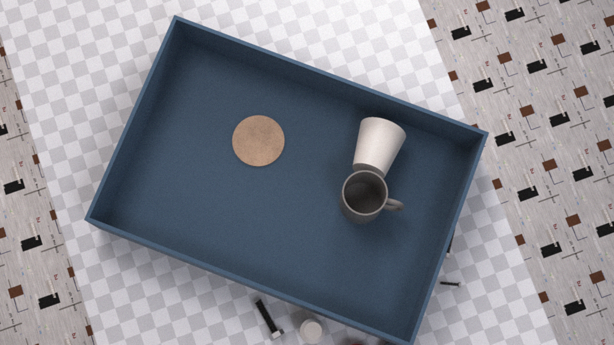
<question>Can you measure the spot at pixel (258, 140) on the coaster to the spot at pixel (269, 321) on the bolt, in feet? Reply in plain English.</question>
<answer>Around 1 foot.</answer>
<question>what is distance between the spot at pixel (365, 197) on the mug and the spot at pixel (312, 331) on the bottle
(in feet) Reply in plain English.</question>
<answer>Just about 1 foot.</answer>
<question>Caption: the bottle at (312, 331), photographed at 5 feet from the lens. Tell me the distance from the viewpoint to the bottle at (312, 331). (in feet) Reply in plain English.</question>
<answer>The camera is 5 feet from the bottle at (312, 331).</answer>
